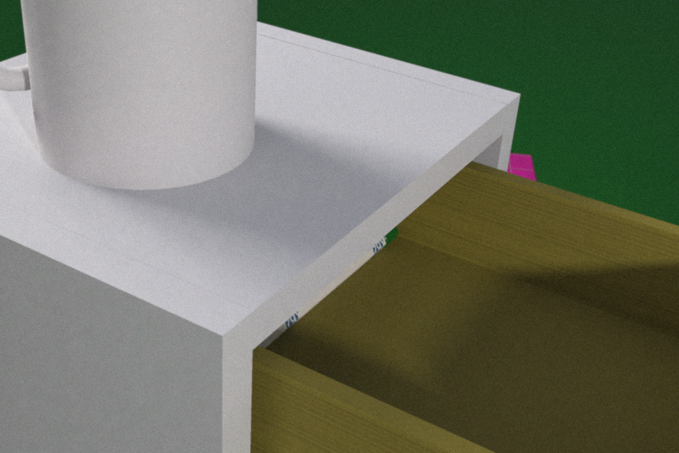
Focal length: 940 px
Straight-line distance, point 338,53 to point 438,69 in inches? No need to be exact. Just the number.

134

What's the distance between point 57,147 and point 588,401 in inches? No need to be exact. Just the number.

9

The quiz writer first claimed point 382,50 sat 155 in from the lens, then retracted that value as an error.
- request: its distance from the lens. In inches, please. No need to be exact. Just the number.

157

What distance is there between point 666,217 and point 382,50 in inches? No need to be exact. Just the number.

61

